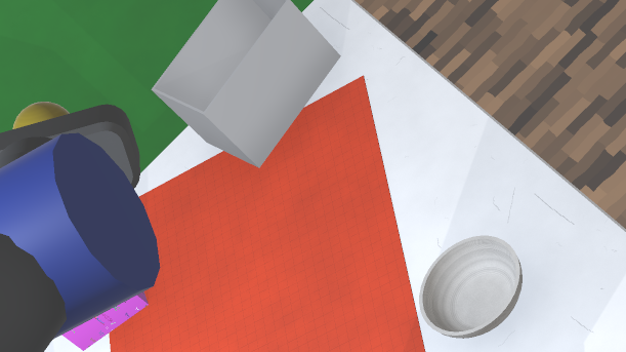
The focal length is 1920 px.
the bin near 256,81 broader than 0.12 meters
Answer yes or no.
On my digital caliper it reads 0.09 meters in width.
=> no
